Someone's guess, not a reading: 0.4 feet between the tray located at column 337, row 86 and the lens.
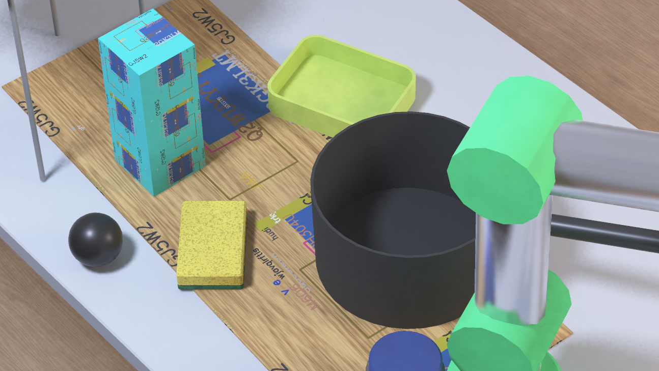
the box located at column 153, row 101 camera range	6.6 feet.
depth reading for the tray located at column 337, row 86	7.3 feet.
